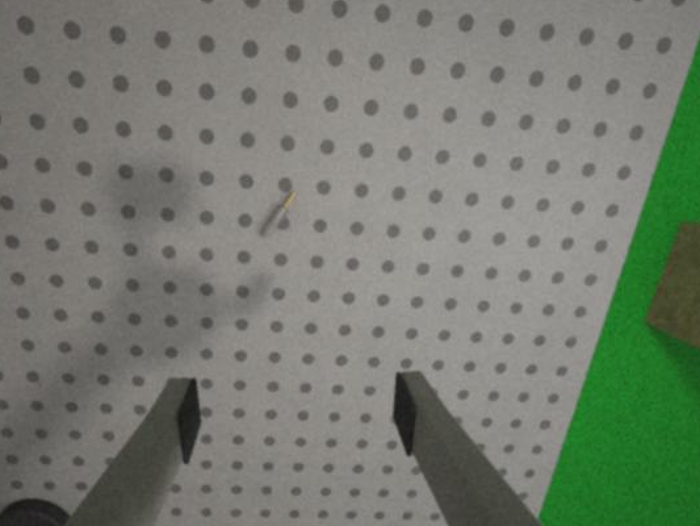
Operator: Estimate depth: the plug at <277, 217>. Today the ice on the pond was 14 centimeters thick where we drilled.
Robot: Along the camera's viewing axis, the plug at <277, 217> is 40.2 centimeters out.
